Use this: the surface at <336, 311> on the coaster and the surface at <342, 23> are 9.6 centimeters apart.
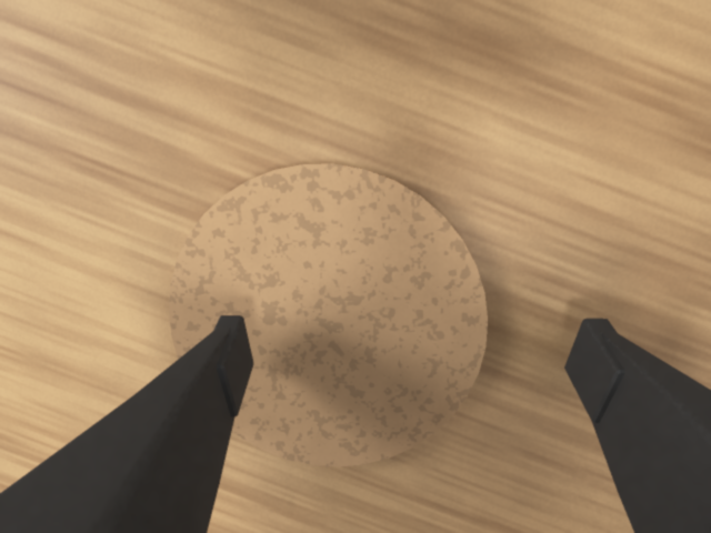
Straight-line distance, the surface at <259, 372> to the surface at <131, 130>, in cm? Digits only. 9.9
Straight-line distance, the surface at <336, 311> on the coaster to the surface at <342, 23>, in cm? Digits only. 9.6
